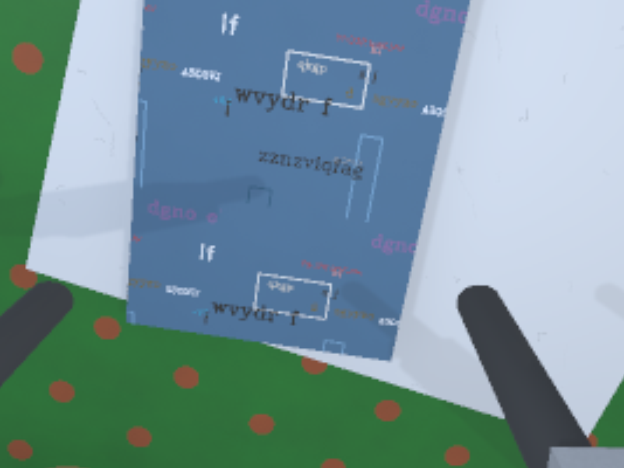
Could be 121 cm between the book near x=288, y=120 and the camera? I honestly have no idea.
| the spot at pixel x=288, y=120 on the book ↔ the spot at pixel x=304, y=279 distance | 9 cm |
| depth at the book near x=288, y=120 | 23 cm |
